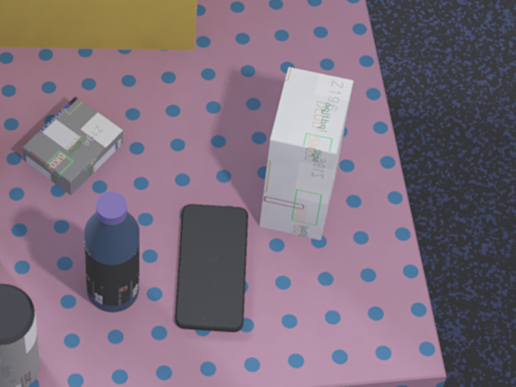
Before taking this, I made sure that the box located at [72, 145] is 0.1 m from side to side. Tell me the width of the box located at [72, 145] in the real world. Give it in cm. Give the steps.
Physical size = 10.0 cm, as given
There's nothing to calculate: the width is 10.0 cm.
